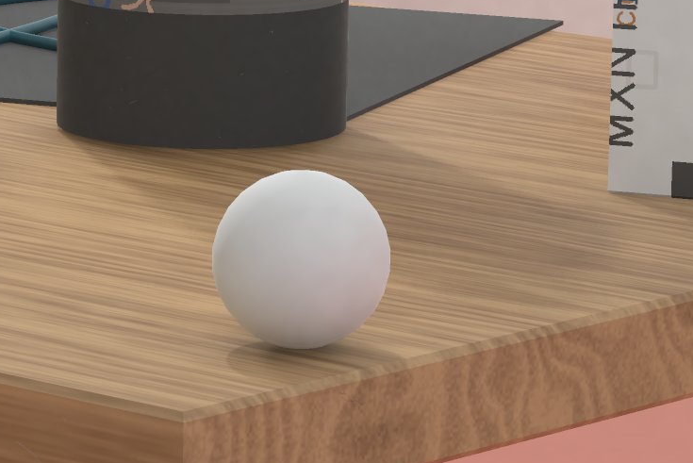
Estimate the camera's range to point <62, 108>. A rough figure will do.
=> 1.5 meters
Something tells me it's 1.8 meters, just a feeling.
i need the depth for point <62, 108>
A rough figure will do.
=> 1.5 meters
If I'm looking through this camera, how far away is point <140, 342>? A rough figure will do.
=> 1.3 meters
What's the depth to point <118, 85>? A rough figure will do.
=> 1.5 meters
